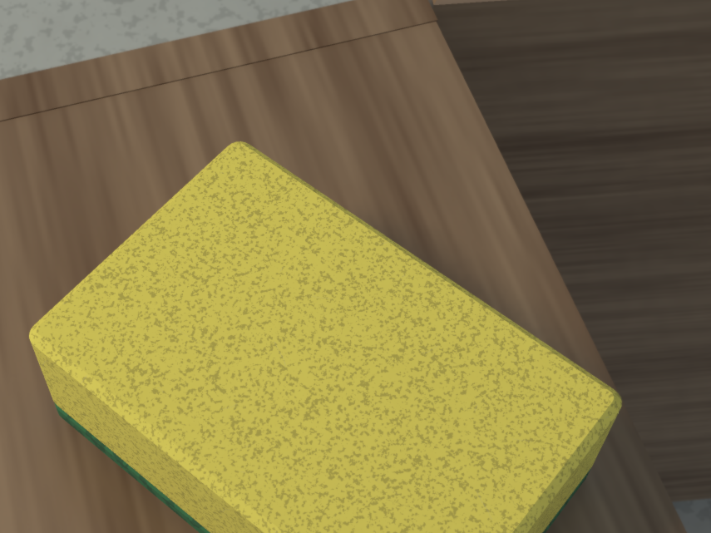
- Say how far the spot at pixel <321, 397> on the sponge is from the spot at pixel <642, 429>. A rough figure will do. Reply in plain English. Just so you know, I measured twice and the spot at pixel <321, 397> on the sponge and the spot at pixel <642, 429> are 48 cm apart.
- I'll go with the given 48 cm.
